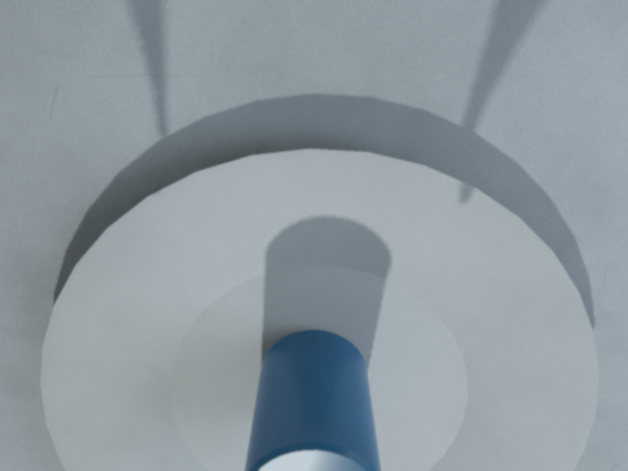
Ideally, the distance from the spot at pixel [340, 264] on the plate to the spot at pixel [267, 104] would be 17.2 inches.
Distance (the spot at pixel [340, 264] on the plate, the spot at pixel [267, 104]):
2.2 inches.
